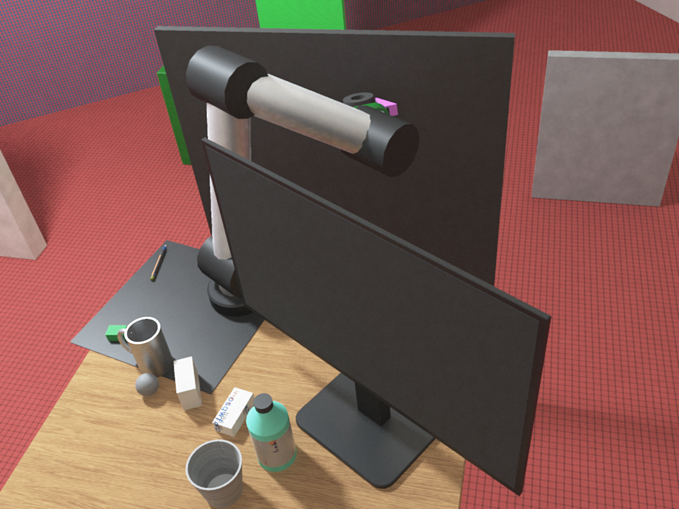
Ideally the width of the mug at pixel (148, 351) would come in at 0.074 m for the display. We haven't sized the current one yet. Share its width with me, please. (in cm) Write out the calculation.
Depth ~ 131.4 cm
Edge pixels: (134, 356), (164, 338)
Size in pixels = sqrt((164 - 134)**2 + (356 - 338)**2) = 35 px
Focal length ~ 700 px
Physical size = depth * size in pixels / focal length = 131.4 * 35 / 700 = 6.6 cm
